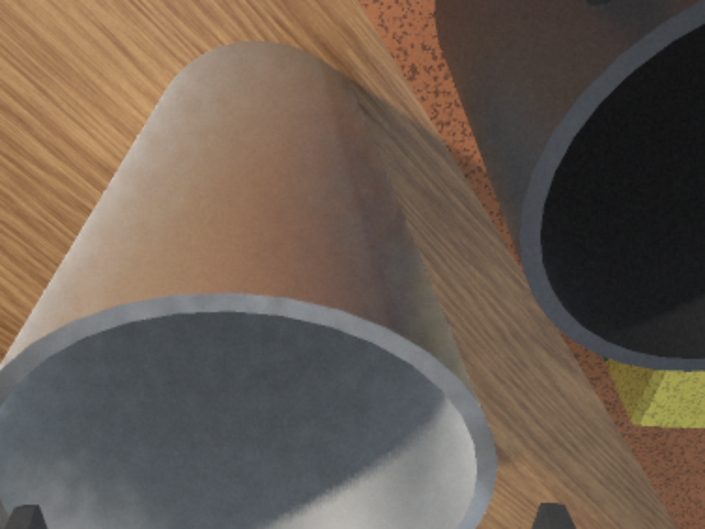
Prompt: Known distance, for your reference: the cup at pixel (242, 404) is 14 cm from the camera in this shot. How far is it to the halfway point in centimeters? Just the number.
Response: 7

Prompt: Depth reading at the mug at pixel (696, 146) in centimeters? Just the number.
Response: 14.1

